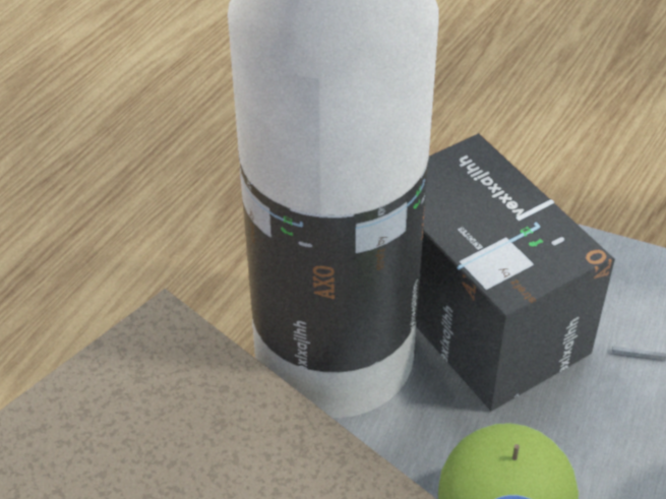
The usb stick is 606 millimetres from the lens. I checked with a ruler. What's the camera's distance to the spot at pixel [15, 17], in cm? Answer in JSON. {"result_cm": 88.3}
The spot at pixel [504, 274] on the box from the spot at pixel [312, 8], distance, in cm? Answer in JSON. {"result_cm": 20}
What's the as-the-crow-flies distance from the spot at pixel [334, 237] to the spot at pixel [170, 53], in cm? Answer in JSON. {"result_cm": 35.9}
